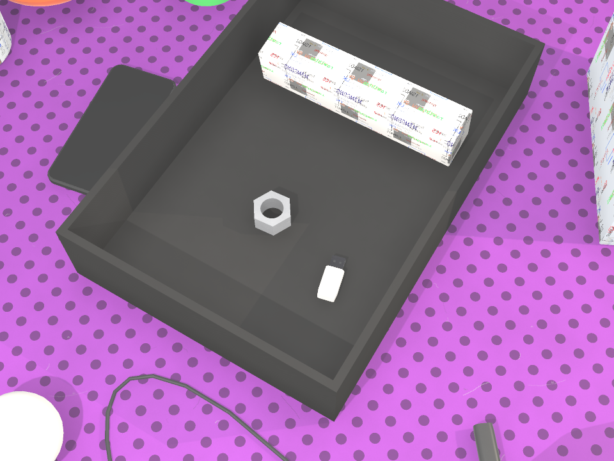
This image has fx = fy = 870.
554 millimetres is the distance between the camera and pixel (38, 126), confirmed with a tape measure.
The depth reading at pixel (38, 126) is 554 millimetres.
